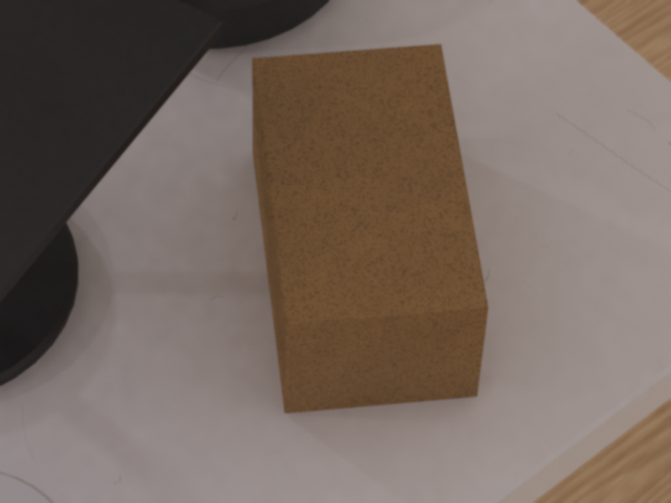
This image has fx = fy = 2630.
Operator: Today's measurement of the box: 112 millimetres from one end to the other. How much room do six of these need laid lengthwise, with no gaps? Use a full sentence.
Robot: It works out to 672 millimetres.
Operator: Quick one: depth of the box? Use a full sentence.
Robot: The depth of the box is 790 millimetres.
